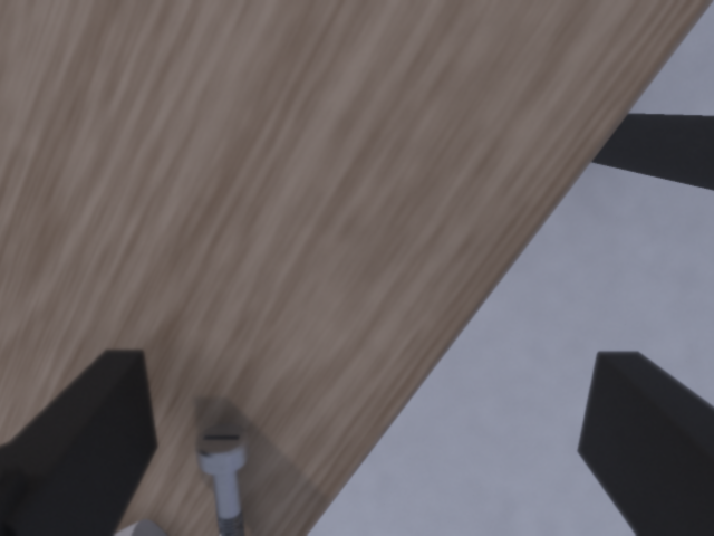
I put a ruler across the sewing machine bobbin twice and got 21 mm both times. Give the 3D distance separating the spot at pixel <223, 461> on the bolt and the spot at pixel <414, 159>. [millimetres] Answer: approx. 71 mm
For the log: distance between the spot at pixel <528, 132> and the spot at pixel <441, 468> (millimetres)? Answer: approx. 1267 mm
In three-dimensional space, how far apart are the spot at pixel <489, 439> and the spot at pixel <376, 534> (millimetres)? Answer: approx. 407 mm
